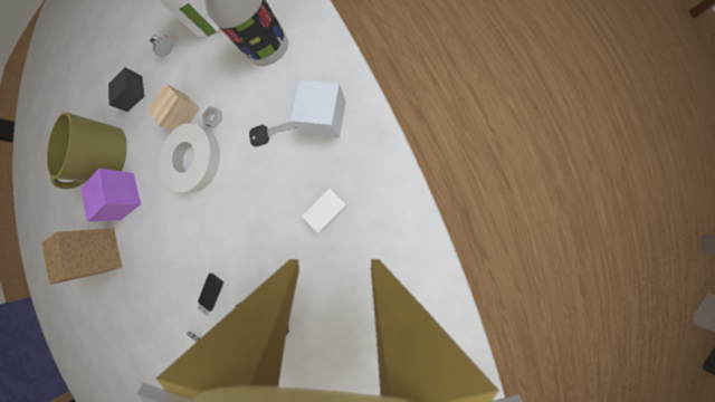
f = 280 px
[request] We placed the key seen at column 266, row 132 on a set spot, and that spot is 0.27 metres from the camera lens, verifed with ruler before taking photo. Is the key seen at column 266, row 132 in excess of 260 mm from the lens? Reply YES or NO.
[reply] YES.
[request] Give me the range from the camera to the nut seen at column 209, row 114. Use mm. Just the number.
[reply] 276
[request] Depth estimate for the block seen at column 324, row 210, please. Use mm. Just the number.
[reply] 251
